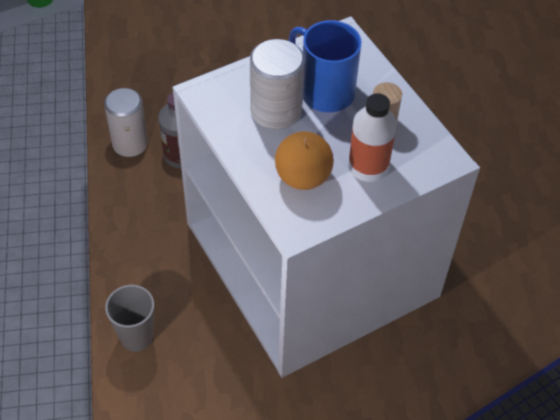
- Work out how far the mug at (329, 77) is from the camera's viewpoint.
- 4.3 feet
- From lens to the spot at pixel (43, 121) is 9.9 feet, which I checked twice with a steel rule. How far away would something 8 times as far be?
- 79.2 feet
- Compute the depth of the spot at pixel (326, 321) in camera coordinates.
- 4.7 feet
